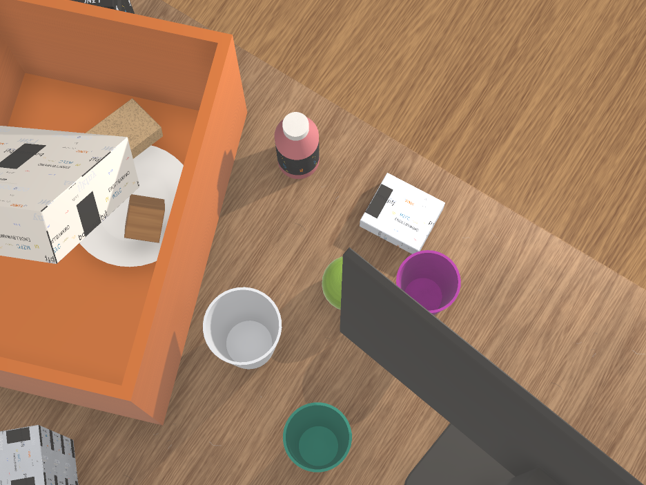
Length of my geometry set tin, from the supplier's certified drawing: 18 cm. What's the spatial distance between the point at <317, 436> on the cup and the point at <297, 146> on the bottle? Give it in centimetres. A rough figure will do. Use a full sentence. Taking depth into account, the point at <317, 436> on the cup and the point at <297, 146> on the bottle are 34 cm apart.
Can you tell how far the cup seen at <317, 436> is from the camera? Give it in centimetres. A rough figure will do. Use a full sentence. The camera is separated from the cup seen at <317, 436> by 130 cm.
